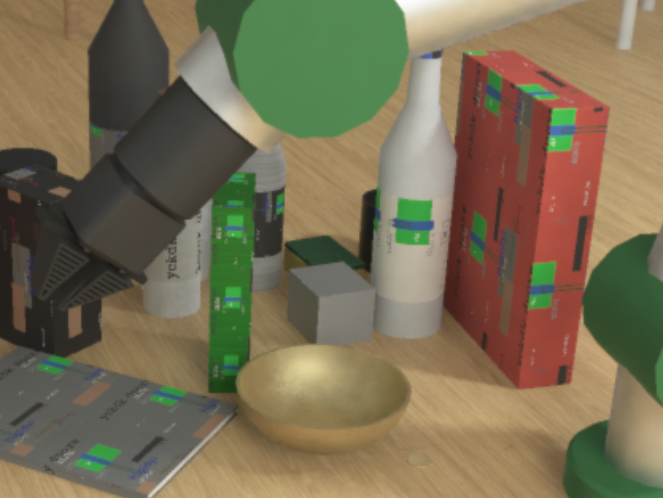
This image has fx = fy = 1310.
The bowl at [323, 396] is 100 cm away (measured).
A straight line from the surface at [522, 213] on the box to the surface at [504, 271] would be 6 cm long.
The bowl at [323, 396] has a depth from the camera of 100 cm.
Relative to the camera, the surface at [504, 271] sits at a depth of 105 cm.
